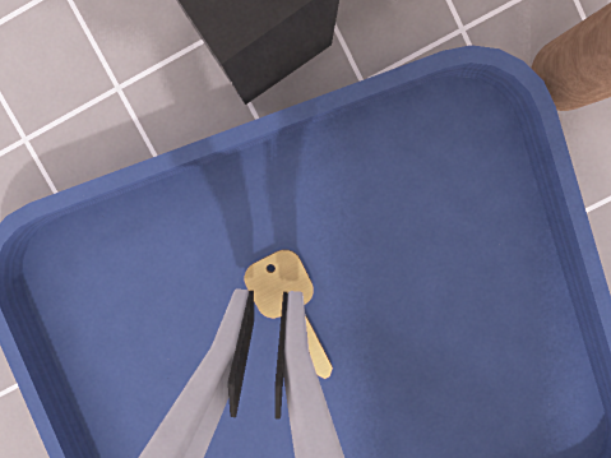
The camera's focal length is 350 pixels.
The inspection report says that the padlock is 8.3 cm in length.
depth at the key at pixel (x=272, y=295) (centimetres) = 15
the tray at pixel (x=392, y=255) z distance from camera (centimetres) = 15.2
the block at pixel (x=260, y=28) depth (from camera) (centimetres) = 10.5
